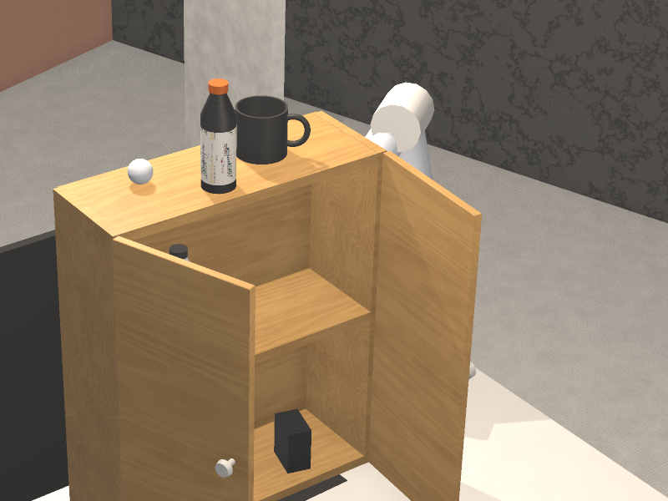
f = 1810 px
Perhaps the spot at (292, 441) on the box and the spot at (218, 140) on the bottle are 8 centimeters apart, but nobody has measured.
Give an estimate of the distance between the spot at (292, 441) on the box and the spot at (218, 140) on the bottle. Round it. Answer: 65 centimeters
